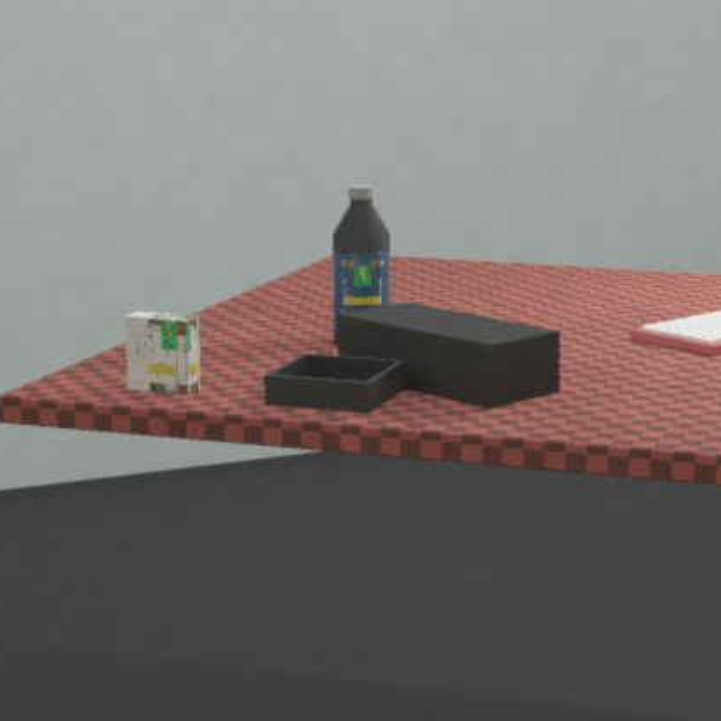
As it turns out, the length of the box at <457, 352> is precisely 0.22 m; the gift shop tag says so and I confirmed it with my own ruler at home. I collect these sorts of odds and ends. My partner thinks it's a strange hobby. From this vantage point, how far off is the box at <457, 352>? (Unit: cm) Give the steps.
Real size ≈ 22.0 cm (your figure)
Opposite edges: (338, 334), (557, 375)
Size in the image = sqrt((557 - 338)^2 + (375 - 334)^2) = 223 px
Focal length ≈ 1990 px
Depth = focal length * real size / size in the image = 1990 * 22.0 / 223 = 196.3 cm
